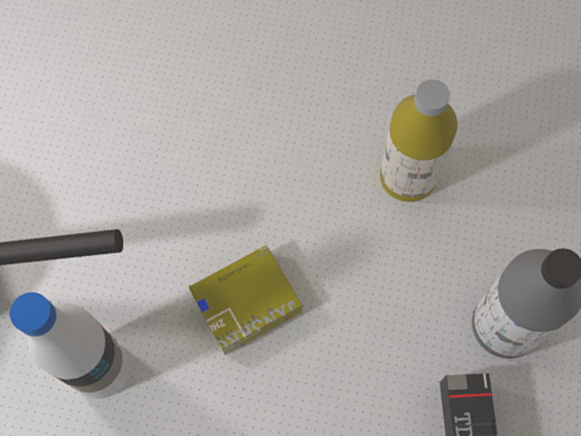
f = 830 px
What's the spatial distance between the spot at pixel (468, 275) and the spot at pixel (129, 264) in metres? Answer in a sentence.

From the spot at pixel (468, 275) to the spot at pixel (129, 264) it is 0.354 metres.

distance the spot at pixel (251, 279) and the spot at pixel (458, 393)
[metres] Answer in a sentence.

A straight line from the spot at pixel (251, 279) to the spot at pixel (458, 393) would be 0.229 metres long.

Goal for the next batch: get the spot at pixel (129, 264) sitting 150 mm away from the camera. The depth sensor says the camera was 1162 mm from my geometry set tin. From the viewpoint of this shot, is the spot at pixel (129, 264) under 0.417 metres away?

No

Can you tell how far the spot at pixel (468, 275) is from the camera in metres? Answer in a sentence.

The camera depth at the spot at pixel (468, 275) is 0.857 metres.

